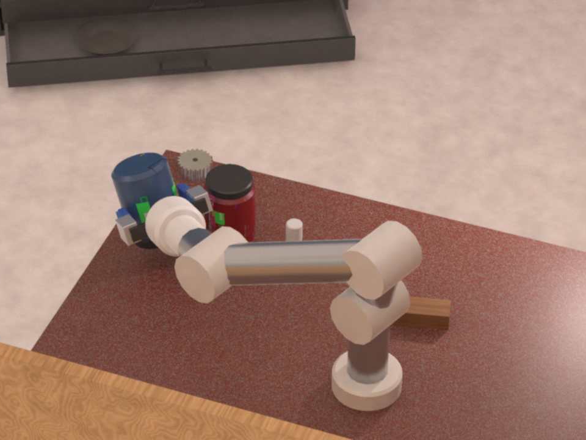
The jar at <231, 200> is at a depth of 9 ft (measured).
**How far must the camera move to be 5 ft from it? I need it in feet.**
4 ft.

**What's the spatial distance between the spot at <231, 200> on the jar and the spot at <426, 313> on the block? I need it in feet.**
1 ft.

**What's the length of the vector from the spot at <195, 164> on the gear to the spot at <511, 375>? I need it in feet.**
2 ft.

